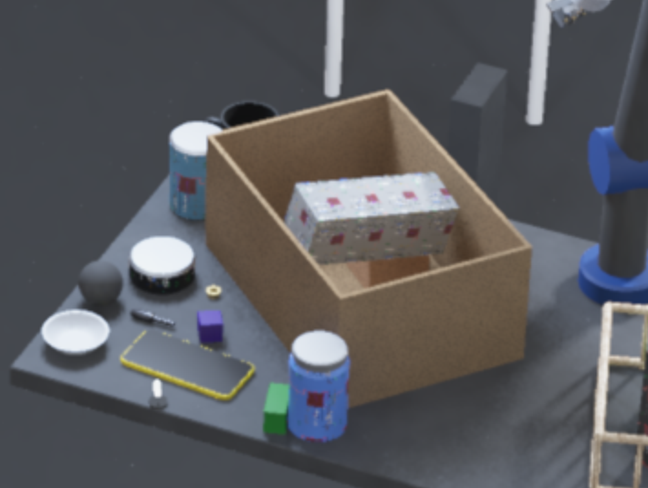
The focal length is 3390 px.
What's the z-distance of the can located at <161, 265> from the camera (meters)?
4.29 m, roughly.
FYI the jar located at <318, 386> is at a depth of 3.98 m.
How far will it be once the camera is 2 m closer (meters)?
That comes to 1.98 m.
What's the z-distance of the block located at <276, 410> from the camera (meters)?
4.03 m from the camera.
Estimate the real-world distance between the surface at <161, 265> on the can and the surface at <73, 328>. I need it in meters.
0.14 m
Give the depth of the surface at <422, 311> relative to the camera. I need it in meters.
It's 4.06 m away.
